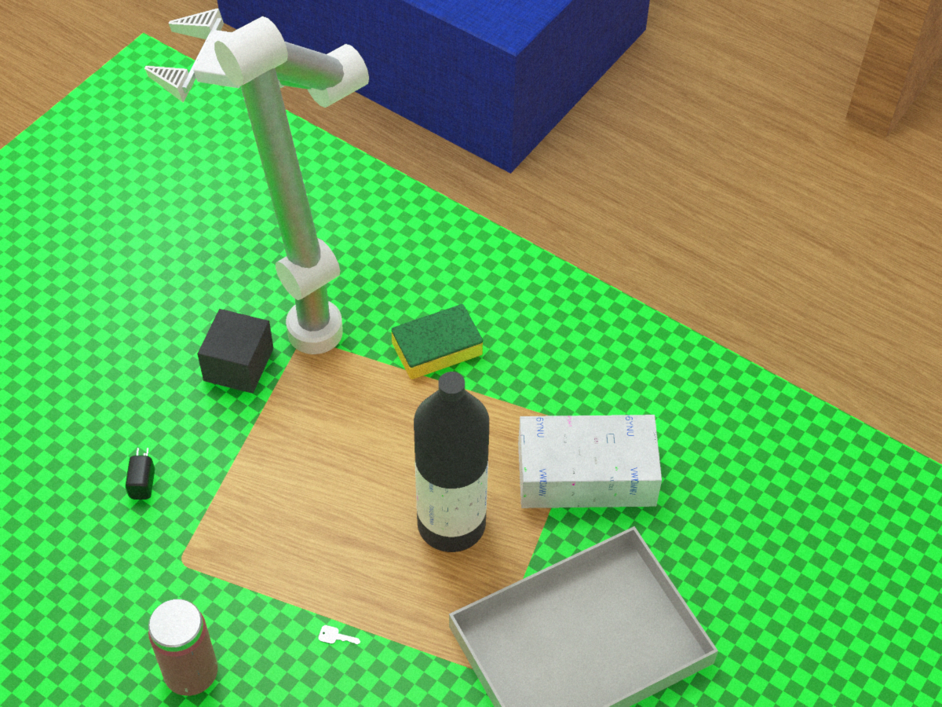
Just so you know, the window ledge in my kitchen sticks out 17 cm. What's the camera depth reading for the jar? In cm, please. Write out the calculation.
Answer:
Real size ≈ 6.3 cm
Edges: (155, 656), (210, 638)
Size in pixels = √((210 − 155)² + (656 − 638)²) = 58 px
Focal length ≈ 1540 px
Depth = focal length × real size ÷ size in pixels = 1540 × 6.3 ÷ 58 = 167.3 cm
